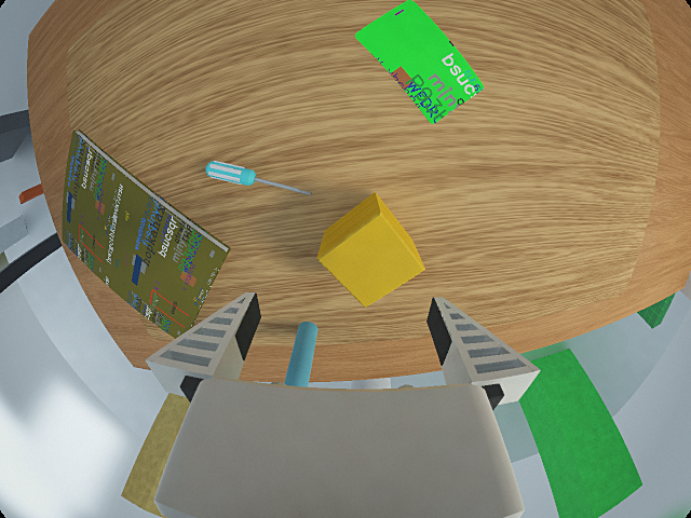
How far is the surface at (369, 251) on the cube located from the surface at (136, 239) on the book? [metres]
0.23

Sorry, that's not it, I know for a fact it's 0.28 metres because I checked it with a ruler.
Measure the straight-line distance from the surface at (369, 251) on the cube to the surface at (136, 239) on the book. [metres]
0.28

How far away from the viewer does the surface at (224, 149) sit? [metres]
0.22

